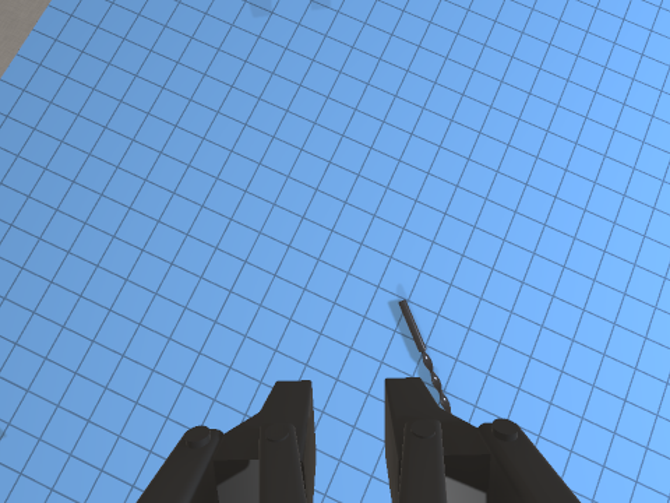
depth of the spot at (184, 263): 19.4 centimetres
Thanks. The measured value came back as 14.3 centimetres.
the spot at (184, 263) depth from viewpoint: 14.3 centimetres
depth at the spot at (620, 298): 14.5 centimetres
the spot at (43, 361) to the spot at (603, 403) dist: 17.9 centimetres
